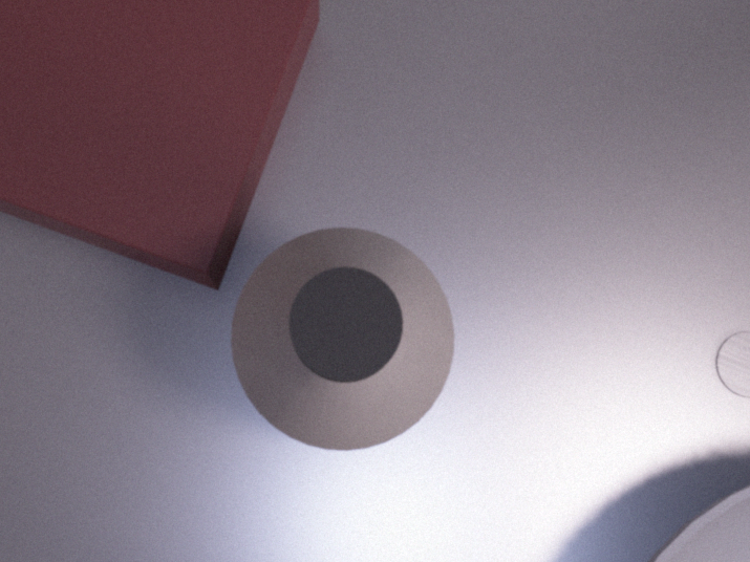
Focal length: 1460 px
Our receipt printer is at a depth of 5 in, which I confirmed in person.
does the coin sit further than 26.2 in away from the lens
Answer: no
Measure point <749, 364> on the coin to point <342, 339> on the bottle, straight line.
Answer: 9.4 in
